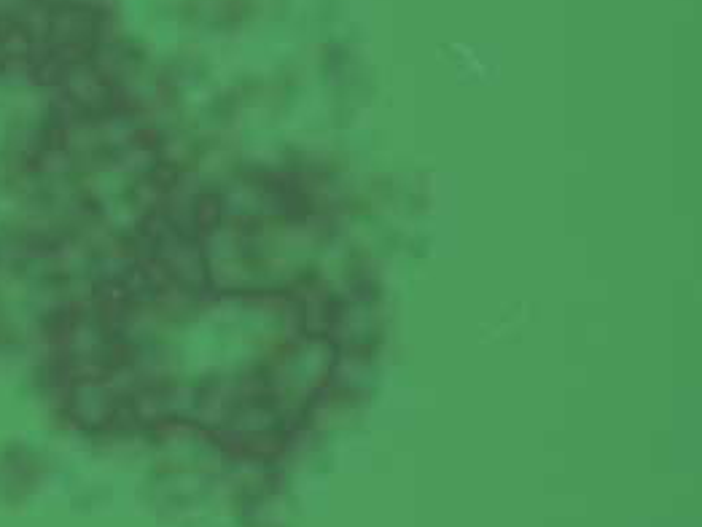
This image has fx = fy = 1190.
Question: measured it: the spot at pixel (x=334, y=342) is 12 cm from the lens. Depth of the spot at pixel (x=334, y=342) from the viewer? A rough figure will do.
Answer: It's 12 cm, as stated.

